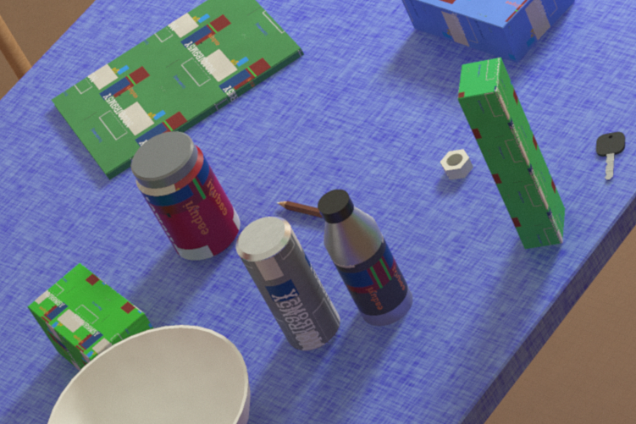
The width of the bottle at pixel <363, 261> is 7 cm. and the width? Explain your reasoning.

True size = 7.0 cm (your figure)
Answer: 7.0 cm
